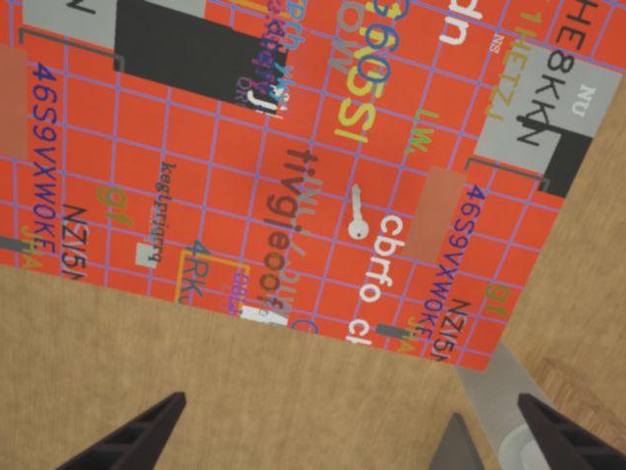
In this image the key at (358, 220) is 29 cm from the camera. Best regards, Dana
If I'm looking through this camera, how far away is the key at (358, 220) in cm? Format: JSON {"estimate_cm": 29}
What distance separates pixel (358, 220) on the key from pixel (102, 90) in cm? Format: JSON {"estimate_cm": 23.8}
